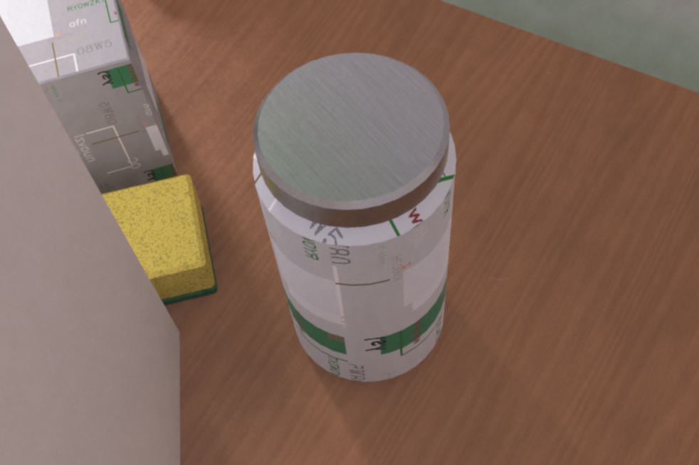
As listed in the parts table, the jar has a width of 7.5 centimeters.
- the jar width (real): 7.5 centimeters
